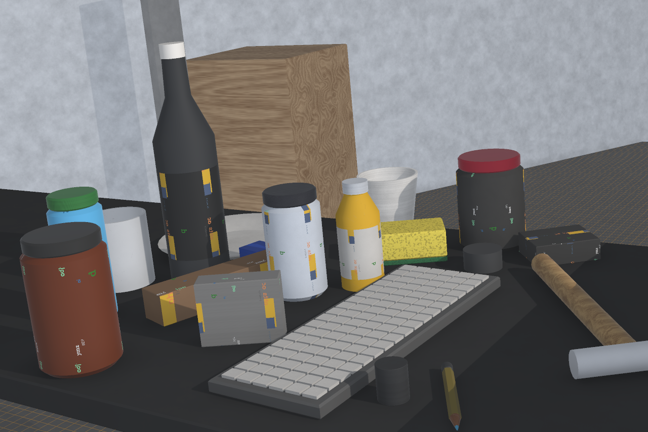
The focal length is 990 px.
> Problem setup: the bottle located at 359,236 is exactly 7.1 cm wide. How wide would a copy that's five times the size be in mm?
355 millimeters.
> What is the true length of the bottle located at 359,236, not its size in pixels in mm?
178 millimeters.
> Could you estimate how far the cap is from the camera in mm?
1631 millimeters.
